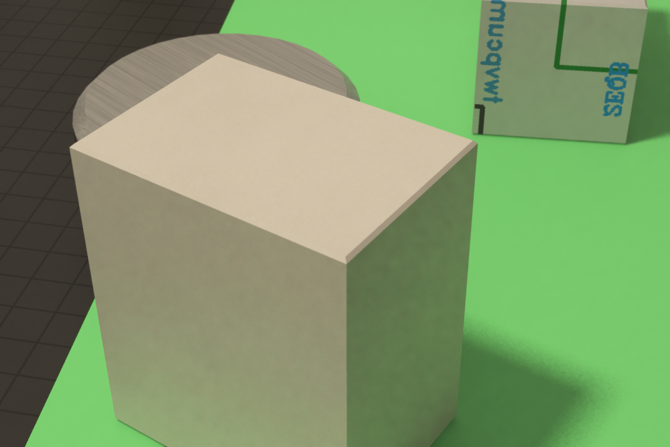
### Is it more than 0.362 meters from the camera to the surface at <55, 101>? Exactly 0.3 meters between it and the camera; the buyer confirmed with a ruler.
no

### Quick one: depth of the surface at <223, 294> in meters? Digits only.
0.169

